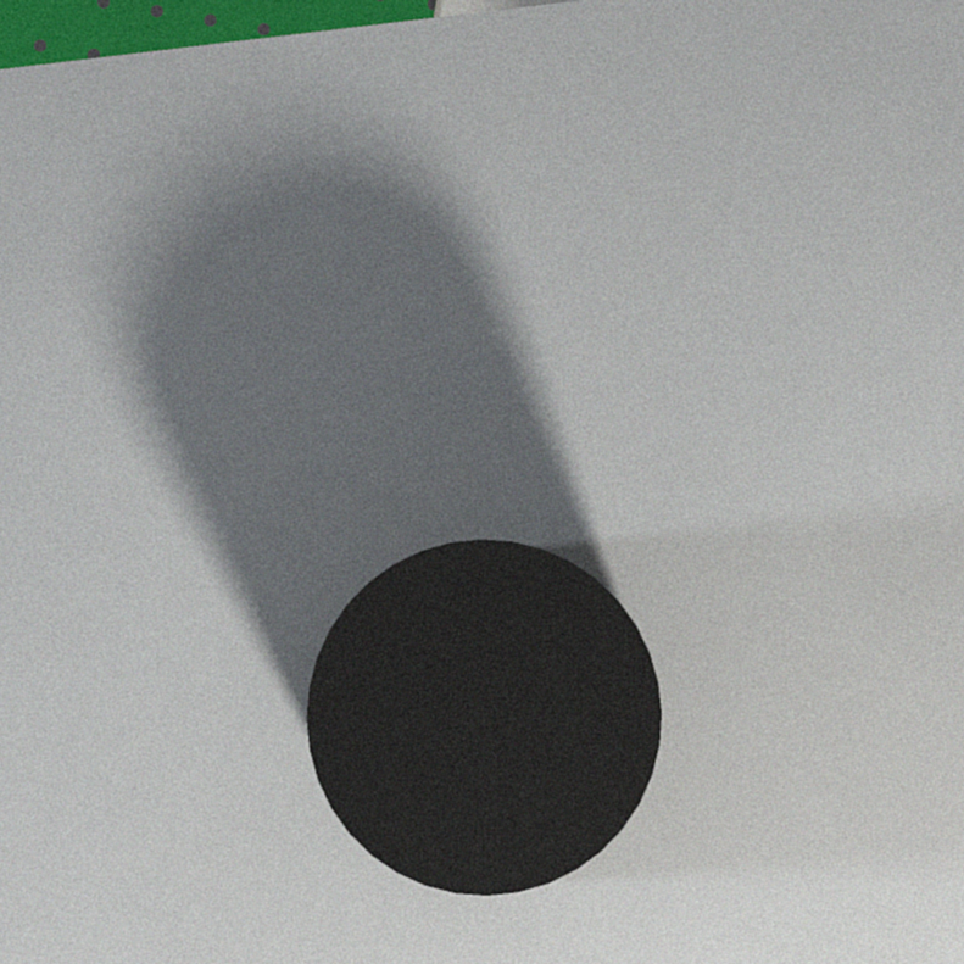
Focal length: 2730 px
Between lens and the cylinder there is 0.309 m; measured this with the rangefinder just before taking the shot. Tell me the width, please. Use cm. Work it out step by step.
Depth ≈ 30.9 cm (your figure)
Endpoints: (359, 843), (609, 593)
Size in the image = √((609 − 359)² + (843 − 593)²) = 354 px
Physical size = depth × size in the image ÷ focal length = 30.9 × 354 ÷ 2730 = 4.0 cm
